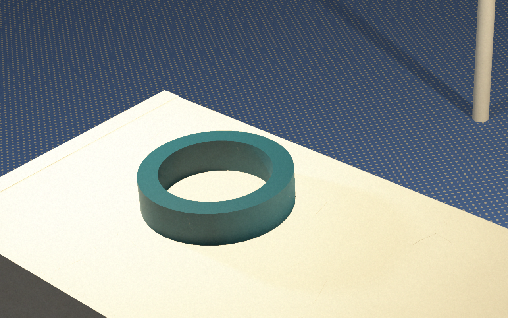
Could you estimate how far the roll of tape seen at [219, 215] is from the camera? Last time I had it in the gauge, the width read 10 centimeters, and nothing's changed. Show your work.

Physical span = 10.0 cm (as stated)
Opposite edges: (138, 192), (294, 184)
Span in the image = √((294 - 138)² + (192 - 184)²) = 156 px
Focal length ≈ 1160 px
Distance = focal length × physical span / span in the image = 1160 × 10.0 / 156 = 74.4 cm
